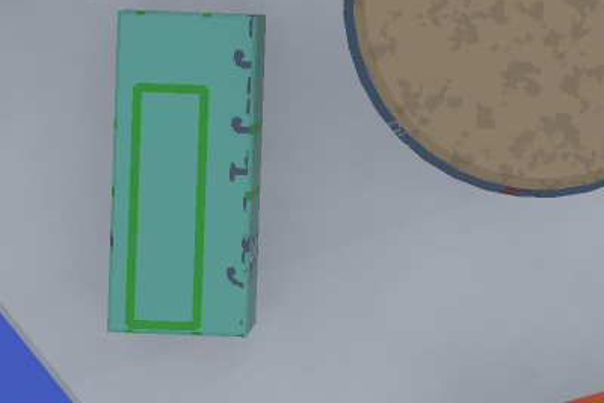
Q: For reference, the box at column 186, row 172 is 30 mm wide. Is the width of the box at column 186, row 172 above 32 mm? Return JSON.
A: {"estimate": false}
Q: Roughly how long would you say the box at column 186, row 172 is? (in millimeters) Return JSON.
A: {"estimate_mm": 65}
